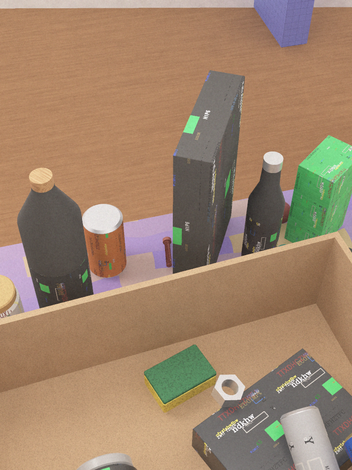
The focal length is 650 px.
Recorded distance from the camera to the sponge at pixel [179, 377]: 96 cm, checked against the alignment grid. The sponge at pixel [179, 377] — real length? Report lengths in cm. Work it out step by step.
Distance from the camera = 96.0 cm (as stated)
Edges: (151, 393), (208, 361)
Apparent size = √((208 - 151)² + (393 - 361)²) = 65 px
Actual size = distance from the camera · apparent size / focal length = 96.0 · 65 / 650 = 9.6 cm
